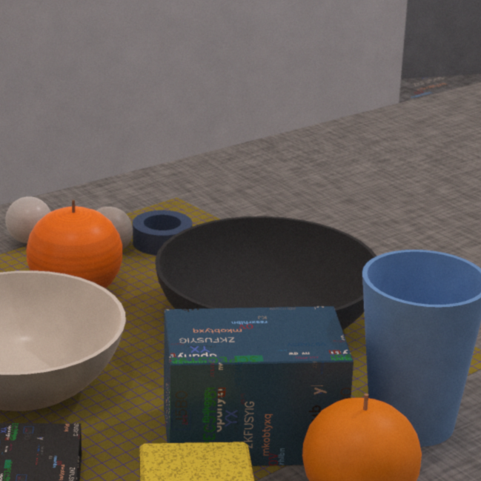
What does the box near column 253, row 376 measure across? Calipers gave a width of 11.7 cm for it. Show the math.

Physical size ≈ 11.7 cm (from the question)
Answer: 11.7 cm
